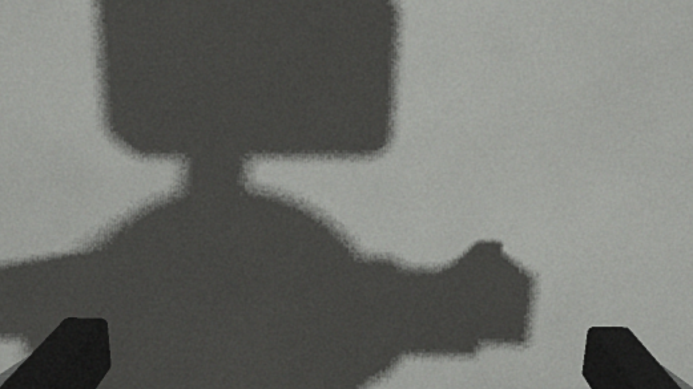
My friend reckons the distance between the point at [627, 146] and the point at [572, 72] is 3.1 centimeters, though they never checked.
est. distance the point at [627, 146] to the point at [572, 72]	2.4 centimeters
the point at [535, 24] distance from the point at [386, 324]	8.5 centimeters
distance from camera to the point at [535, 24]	14.1 centimeters
